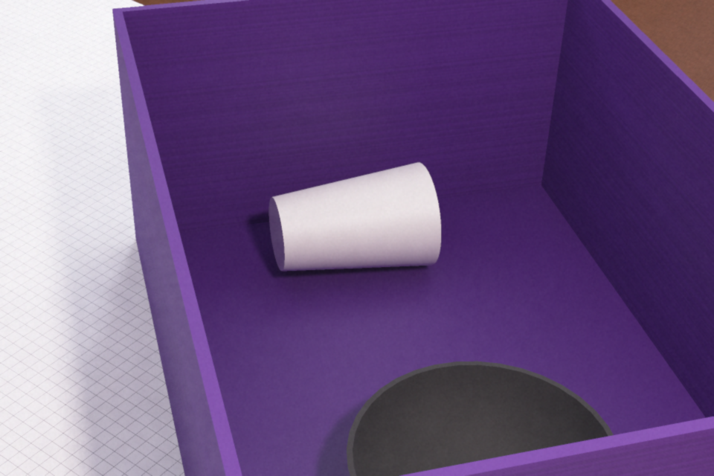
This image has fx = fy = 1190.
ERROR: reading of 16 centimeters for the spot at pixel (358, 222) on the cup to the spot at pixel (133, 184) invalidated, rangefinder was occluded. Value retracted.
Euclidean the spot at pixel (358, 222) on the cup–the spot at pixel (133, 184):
14.3 centimeters
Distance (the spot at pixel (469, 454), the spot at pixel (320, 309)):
15.2 centimeters
